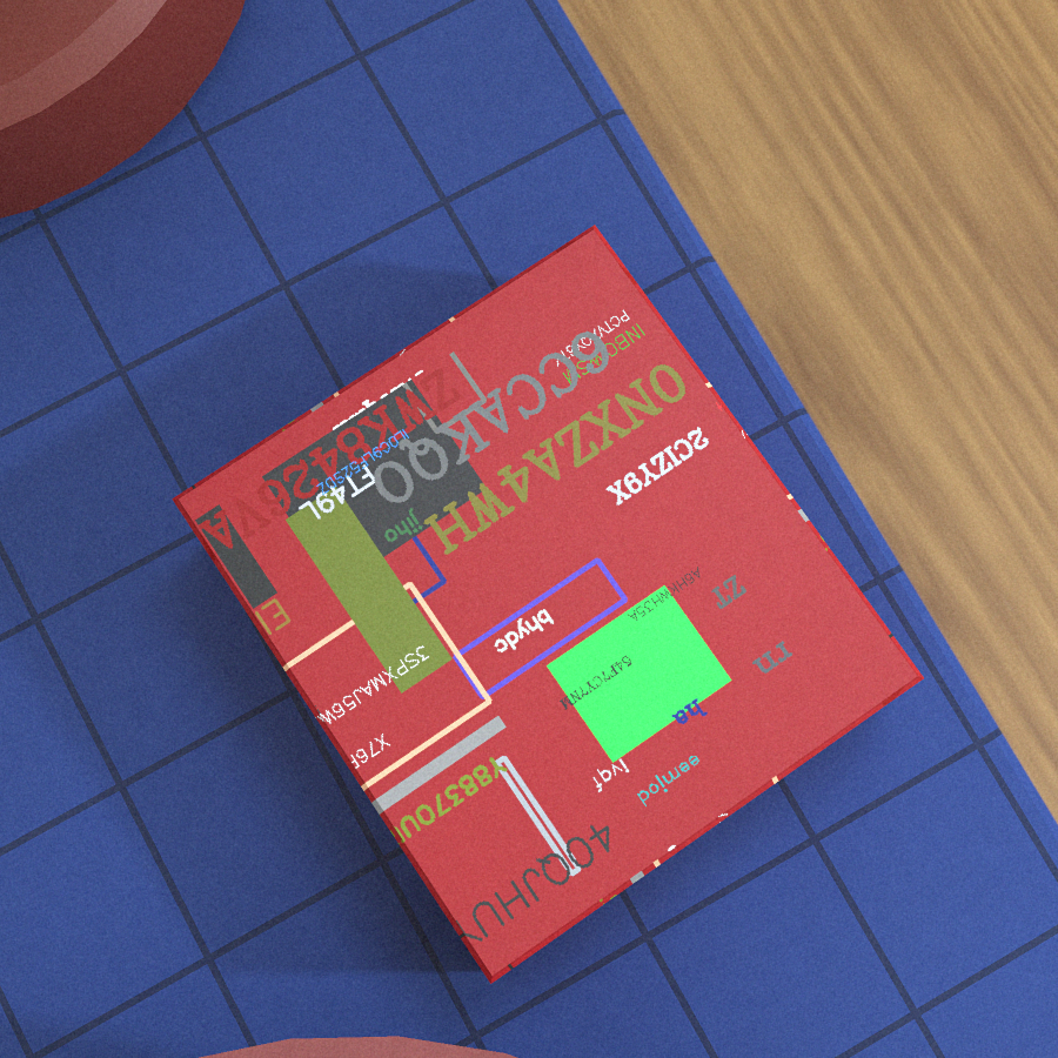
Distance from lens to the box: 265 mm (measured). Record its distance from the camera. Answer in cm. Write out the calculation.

Distance = 26.5 cm (as stated)
No estimate is needed, so the answer is 26.5 cm.
